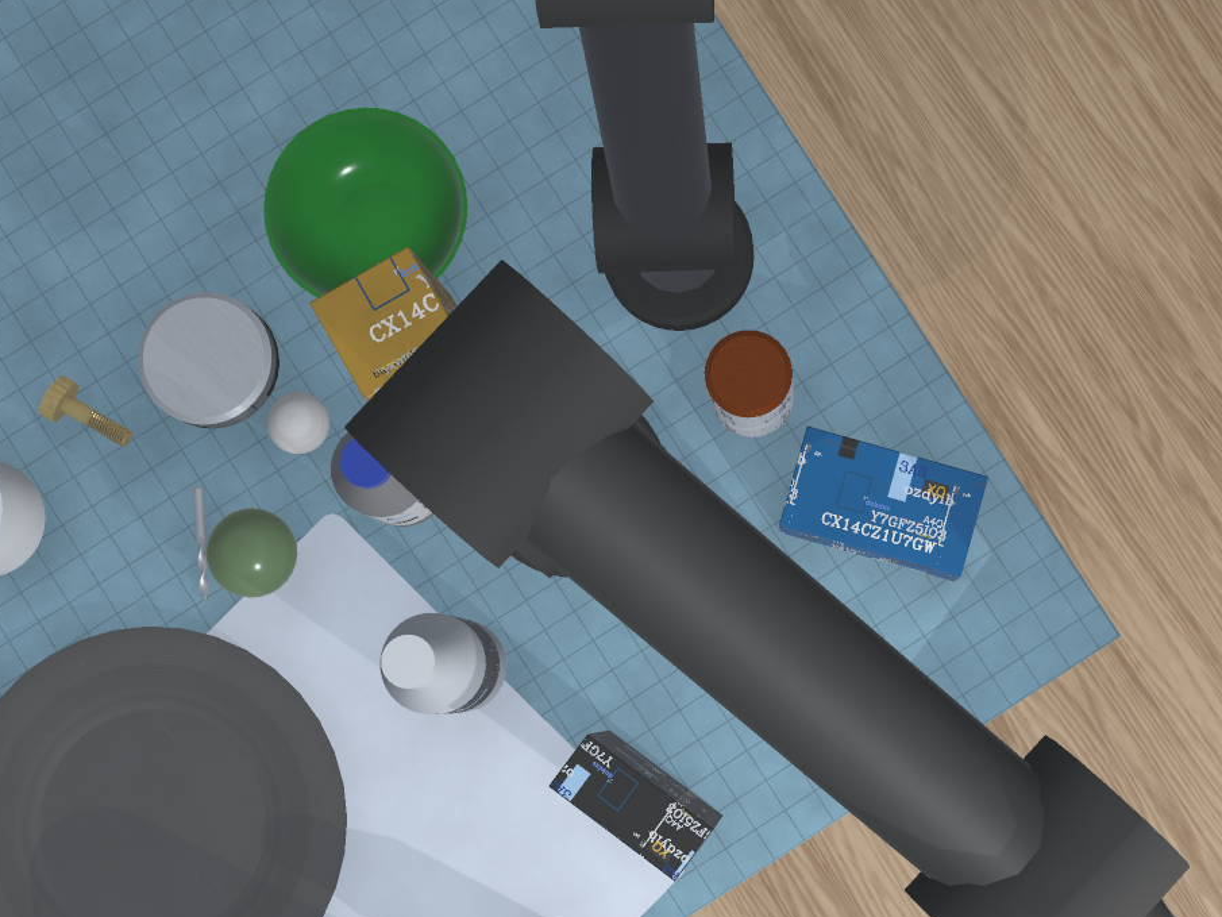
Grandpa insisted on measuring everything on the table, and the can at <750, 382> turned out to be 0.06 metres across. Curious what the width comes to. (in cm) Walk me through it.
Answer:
Real size ≈ 6.0 cm (your figure)
There's nothing to calculate: the width is 6.0 cm.
